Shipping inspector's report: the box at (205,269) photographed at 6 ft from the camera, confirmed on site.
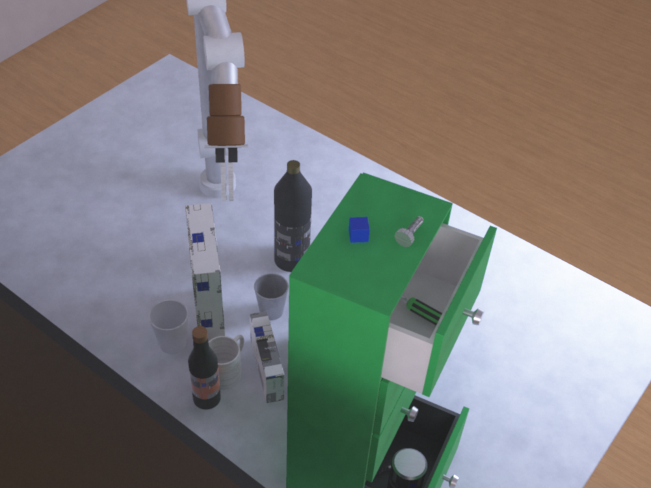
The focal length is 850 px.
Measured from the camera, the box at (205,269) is 6 ft away.
